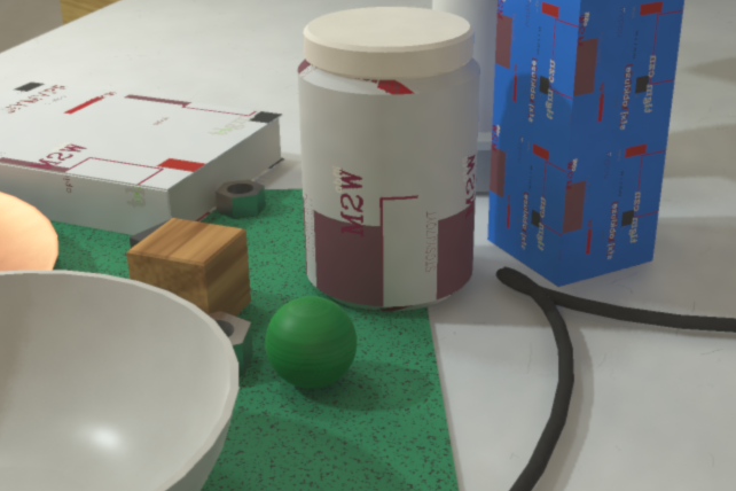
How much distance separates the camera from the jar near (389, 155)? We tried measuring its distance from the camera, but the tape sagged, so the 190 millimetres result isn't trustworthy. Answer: Approx. 486 millimetres
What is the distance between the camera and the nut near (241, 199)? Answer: Approx. 628 millimetres
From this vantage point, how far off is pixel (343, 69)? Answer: Approx. 479 millimetres
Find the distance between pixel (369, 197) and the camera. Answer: Approx. 496 millimetres
